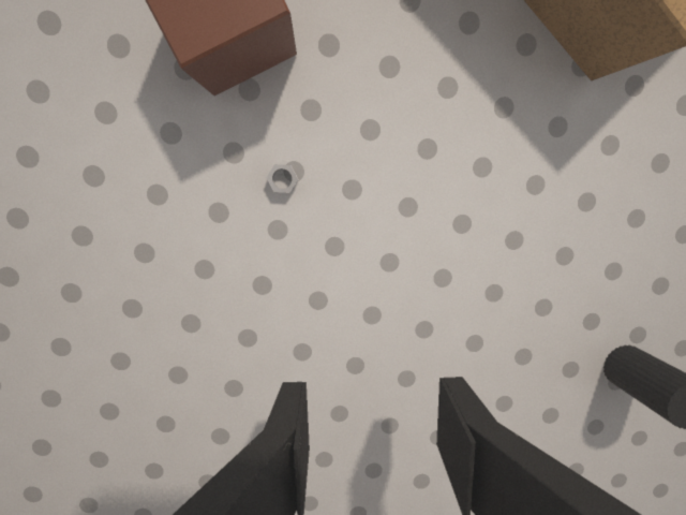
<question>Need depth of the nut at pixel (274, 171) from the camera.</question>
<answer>Somewhere near 13.6 centimeters.</answer>
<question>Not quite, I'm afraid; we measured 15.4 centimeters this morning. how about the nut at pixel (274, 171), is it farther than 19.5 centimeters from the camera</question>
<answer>No</answer>
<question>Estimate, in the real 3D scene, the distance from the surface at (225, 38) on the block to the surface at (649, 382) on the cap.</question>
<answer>Straight line: 20.6 centimeters.</answer>
